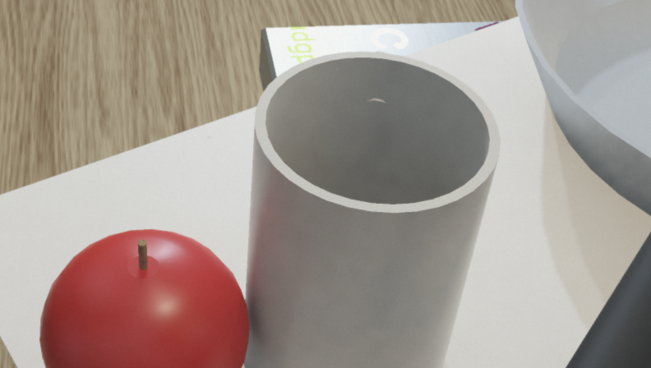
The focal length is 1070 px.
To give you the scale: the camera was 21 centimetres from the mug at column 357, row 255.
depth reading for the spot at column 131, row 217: 30 centimetres
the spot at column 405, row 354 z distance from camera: 23 centimetres
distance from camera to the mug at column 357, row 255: 21 centimetres
